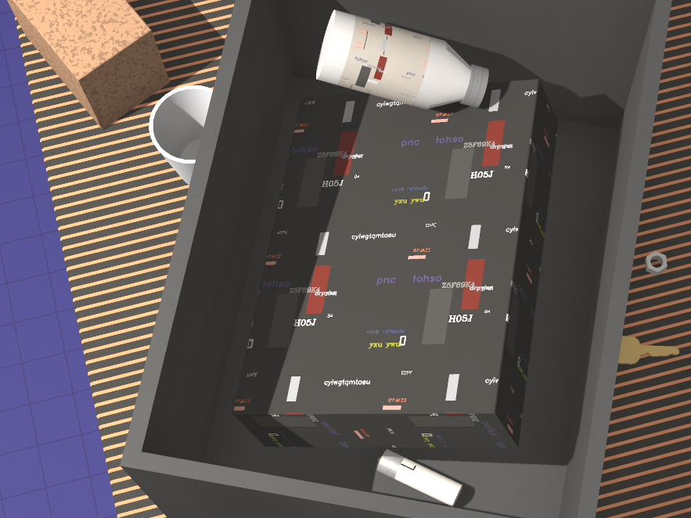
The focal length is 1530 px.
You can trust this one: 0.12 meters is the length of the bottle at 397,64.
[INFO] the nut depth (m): 1.19
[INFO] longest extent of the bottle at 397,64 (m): 0.12
